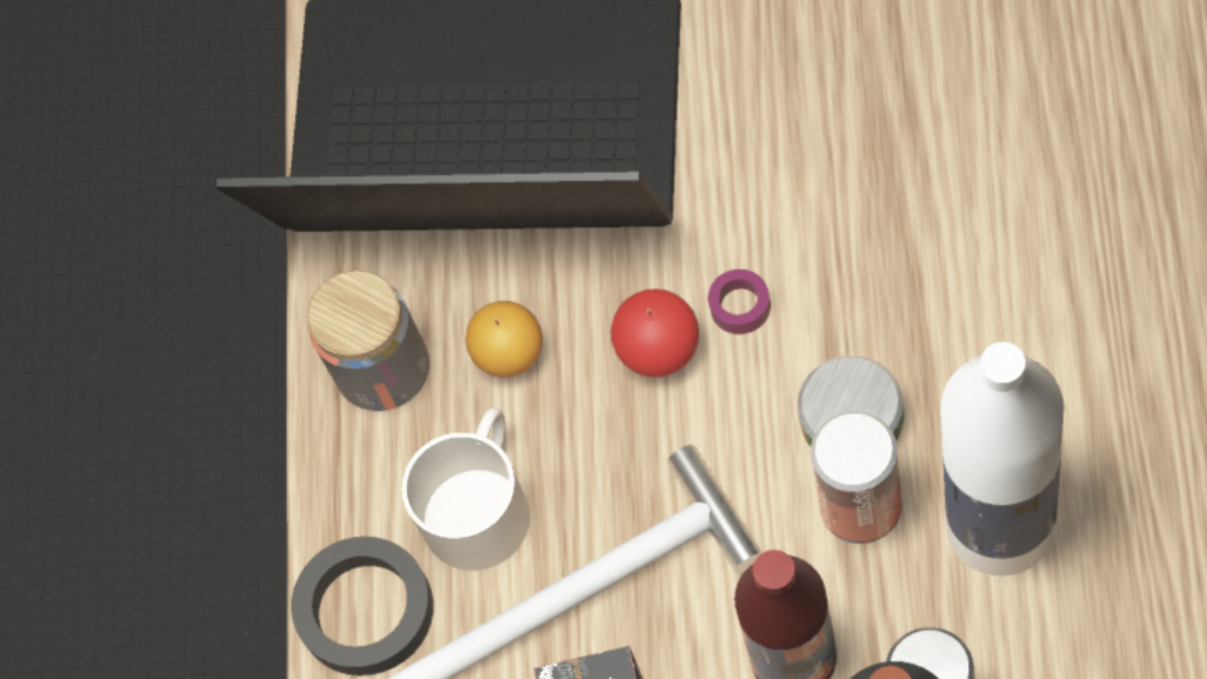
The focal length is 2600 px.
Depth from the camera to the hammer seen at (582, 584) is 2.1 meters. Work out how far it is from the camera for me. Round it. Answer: 2.1 meters
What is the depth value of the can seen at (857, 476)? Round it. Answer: roughly 2 meters
